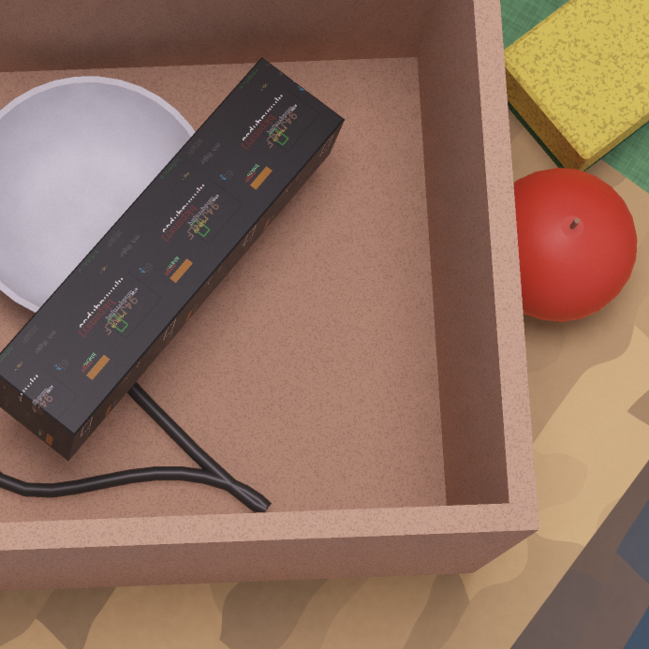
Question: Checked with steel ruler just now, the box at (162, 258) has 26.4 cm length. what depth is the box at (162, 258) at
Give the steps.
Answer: Actual size = 26.4 cm (given)
Opposite edges: (20, 422), (304, 89)
Size in pixels = √((304 − 20)² + (422 − 89)²) = 438 px
Focal length ≈ 2110 px
Depth = focal length × actual size ÷ size in pixels = 2110 × 26.4 ÷ 438 = 127.2 cm
